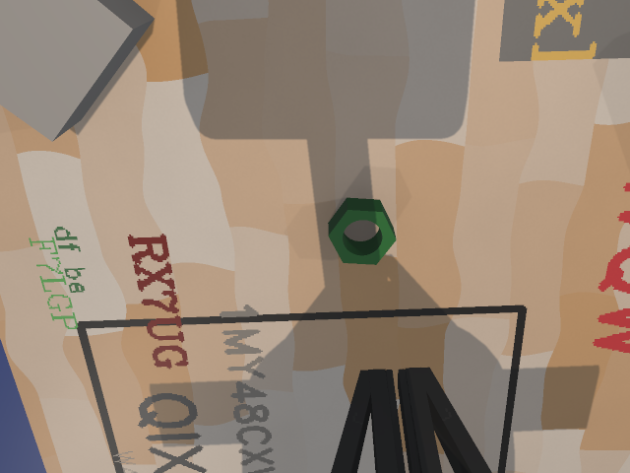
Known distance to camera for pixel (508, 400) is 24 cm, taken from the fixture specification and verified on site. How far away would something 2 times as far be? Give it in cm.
48 cm
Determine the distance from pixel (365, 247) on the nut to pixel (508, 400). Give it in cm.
9.5 cm
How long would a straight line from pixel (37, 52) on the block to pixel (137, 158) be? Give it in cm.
4.5 cm
